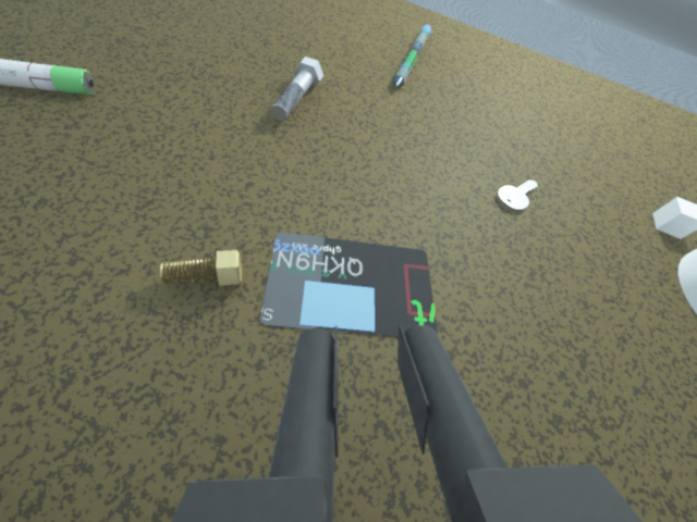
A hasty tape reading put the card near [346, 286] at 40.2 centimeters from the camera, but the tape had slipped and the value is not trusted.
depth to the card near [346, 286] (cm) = 16.1
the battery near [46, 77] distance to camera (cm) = 19.3
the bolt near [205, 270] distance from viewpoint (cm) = 14
